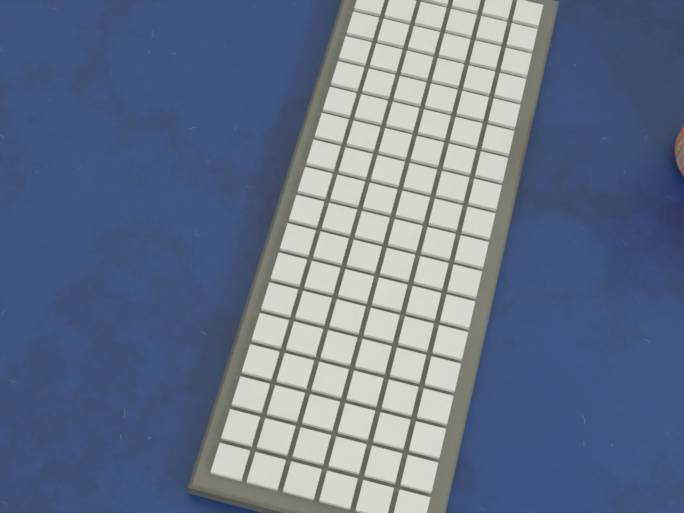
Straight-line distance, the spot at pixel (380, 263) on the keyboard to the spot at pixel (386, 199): 0.04 meters.
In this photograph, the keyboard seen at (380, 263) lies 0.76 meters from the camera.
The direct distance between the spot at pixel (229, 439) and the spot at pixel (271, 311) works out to 0.08 meters.
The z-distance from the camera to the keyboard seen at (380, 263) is 0.76 meters.
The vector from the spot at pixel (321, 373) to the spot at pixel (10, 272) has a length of 0.19 meters.
